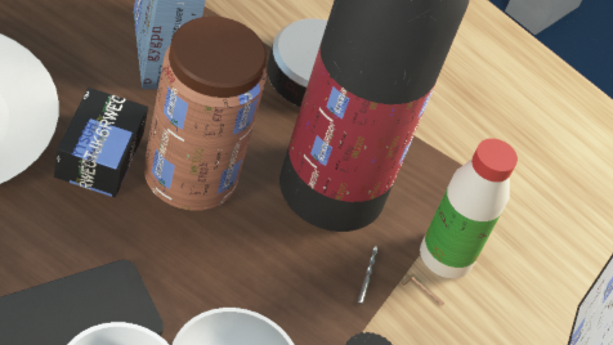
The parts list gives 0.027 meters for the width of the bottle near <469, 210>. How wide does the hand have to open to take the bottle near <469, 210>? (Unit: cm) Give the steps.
True size ≈ 2.7 cm (given)
There's nothing to calculate: the width is 2.7 cm.
